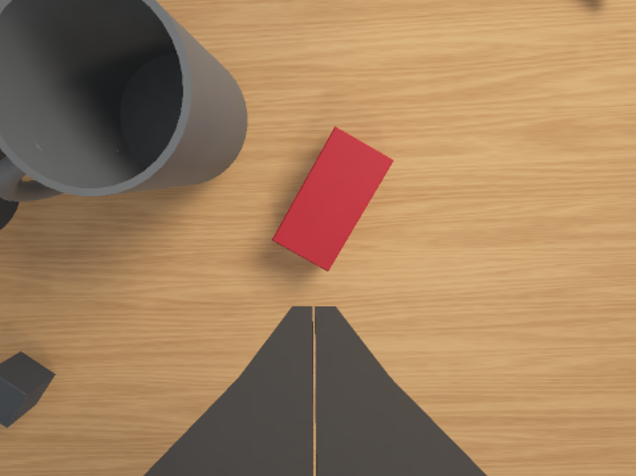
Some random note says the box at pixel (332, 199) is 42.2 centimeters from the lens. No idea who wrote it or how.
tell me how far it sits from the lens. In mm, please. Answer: 229 millimeters.
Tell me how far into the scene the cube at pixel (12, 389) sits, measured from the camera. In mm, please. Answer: 255 millimeters.
